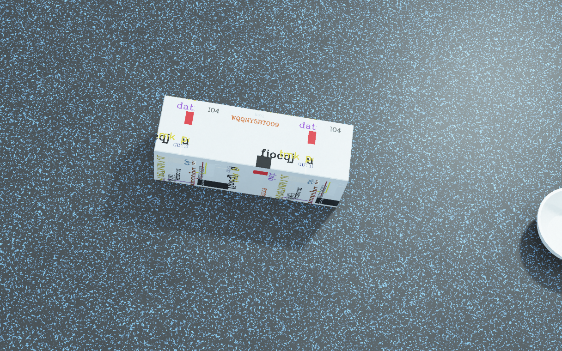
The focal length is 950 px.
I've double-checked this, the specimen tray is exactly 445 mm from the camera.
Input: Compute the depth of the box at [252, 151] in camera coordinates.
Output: ~967 mm
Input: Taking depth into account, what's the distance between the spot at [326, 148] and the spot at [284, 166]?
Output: ~49 mm
